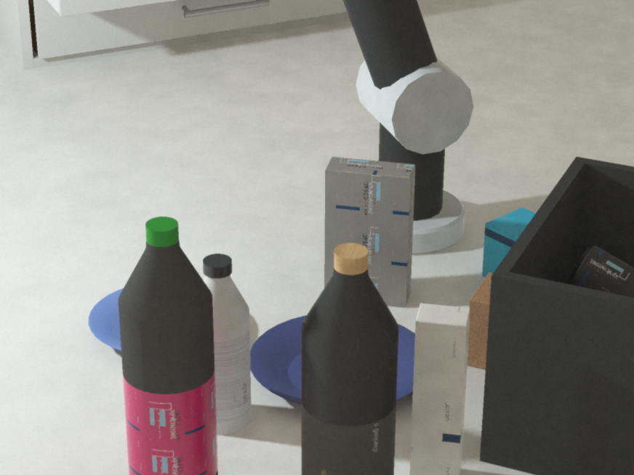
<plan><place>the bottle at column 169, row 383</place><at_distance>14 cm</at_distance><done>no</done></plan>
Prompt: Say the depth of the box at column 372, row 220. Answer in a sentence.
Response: The depth of the box at column 372, row 220 is 192 cm.

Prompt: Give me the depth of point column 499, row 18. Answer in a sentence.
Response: The depth at point column 499, row 18 is 286 cm.

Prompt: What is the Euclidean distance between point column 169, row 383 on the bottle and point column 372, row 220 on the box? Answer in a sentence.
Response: As the crow flies, point column 169, row 383 on the bottle to point column 372, row 220 on the box is 48 cm.

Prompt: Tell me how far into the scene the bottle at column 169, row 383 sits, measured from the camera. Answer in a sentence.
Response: The bottle at column 169, row 383 is at a depth of 151 cm.

